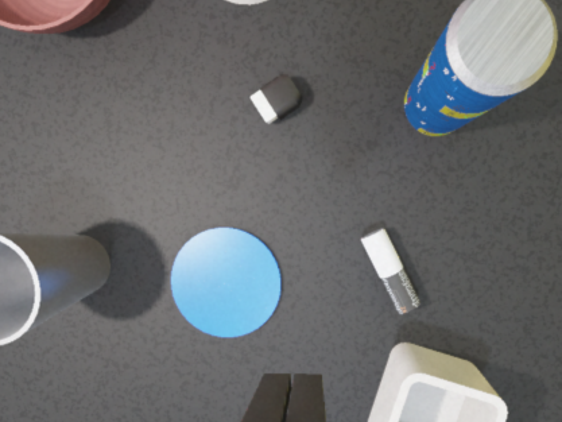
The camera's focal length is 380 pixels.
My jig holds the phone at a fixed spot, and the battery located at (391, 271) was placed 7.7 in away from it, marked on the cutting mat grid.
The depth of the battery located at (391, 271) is 7.7 in.
